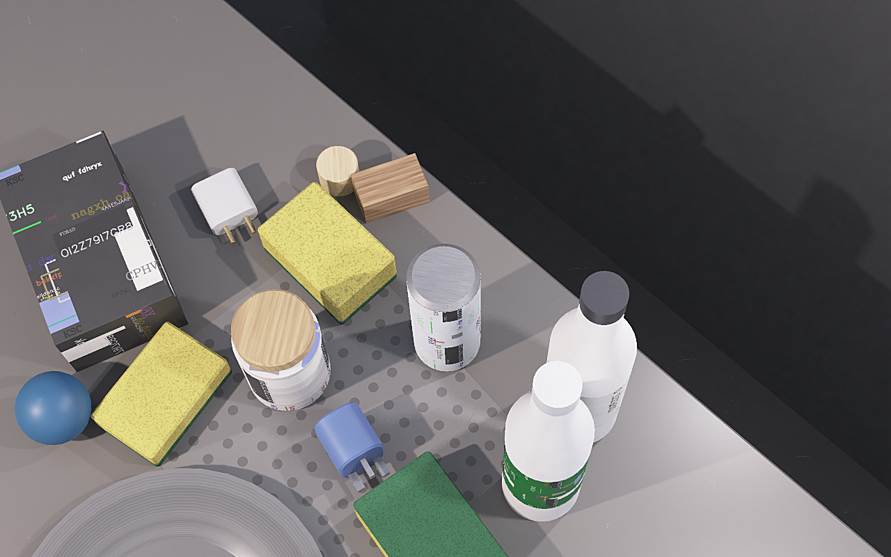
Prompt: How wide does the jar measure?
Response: 63 millimeters.

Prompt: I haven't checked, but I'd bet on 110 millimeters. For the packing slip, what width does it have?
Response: 63 millimeters.

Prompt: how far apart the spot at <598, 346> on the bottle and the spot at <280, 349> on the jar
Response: 235 millimeters.

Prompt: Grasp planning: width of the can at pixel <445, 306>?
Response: 51 millimeters.

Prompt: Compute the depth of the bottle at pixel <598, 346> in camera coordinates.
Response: 868 millimeters.

